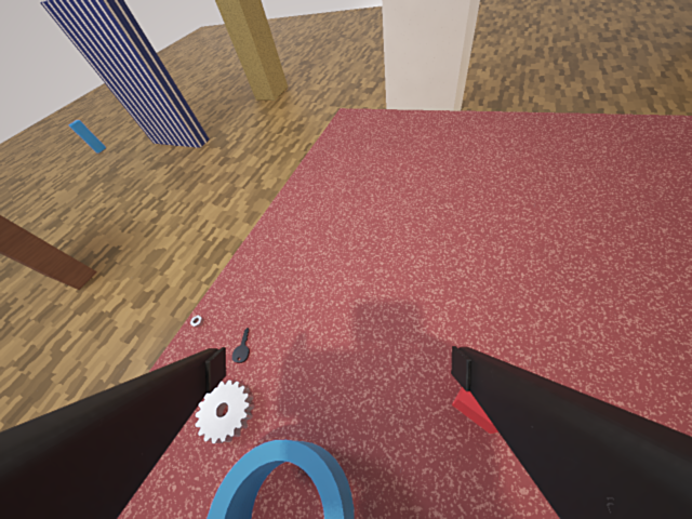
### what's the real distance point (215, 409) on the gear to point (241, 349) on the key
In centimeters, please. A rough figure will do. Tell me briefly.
Roughly 6 centimetres.

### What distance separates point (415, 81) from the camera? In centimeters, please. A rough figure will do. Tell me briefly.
I'd estimate 113 centimetres.

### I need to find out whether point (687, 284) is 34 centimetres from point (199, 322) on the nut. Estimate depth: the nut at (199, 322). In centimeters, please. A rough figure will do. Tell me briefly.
That's 35 centimetres.

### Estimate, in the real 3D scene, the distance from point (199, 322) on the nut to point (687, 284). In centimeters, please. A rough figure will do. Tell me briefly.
The distance is about 55 centimetres.

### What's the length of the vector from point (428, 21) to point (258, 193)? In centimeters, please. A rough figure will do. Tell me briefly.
About 113 centimetres, straight-line.

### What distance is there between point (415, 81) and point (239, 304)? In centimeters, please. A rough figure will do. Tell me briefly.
That's roughly 121 centimetres.

